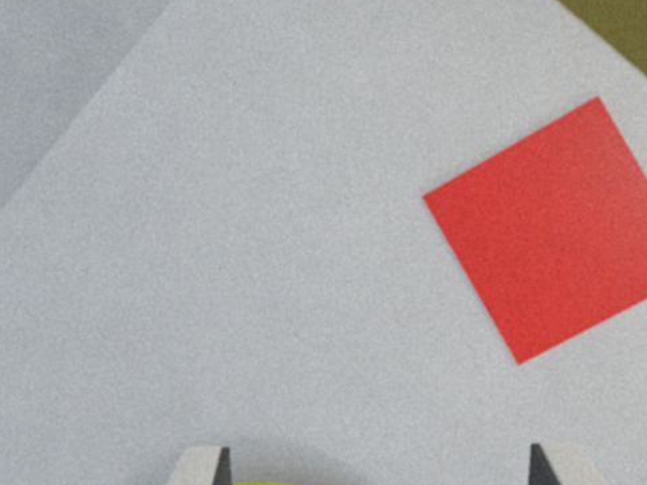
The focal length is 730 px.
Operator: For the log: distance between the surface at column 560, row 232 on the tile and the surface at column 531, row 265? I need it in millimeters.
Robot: About 23 mm
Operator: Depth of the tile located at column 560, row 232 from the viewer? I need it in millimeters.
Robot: About 381 mm
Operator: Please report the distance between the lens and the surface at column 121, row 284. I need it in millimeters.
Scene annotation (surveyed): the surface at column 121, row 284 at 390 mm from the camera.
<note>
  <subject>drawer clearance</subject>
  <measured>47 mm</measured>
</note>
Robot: 390 mm
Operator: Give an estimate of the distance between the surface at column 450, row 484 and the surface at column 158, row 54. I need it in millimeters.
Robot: About 266 mm
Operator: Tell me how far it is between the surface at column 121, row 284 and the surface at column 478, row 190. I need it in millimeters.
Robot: About 193 mm
